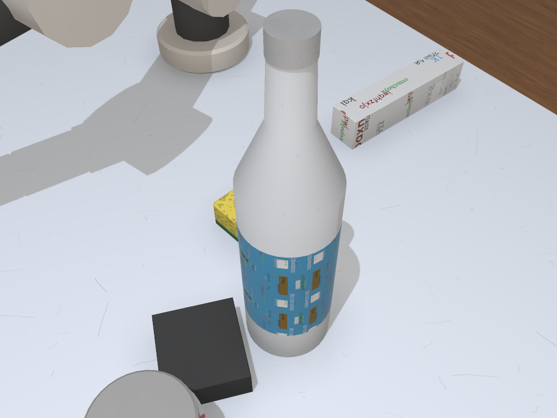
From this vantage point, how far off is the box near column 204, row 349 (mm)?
458
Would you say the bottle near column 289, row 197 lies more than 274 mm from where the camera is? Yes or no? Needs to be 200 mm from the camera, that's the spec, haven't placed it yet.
yes
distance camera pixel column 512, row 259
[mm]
554
